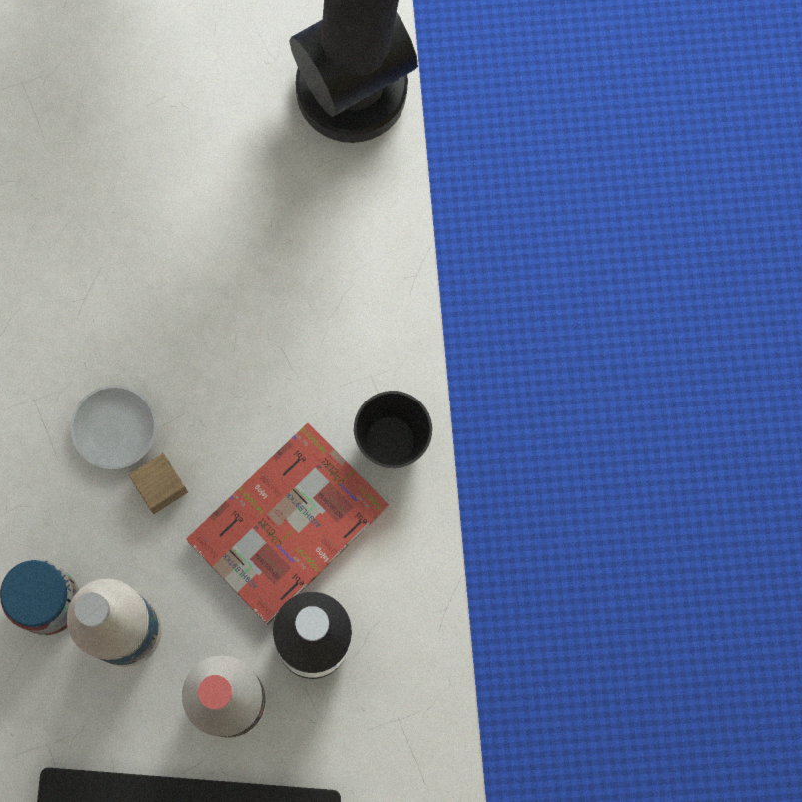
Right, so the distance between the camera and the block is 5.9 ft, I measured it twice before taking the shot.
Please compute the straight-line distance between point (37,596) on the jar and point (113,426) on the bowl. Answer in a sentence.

I get 0.7 ft.

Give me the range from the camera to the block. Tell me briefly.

5.9 ft from the camera.

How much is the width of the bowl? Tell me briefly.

0.3 ft

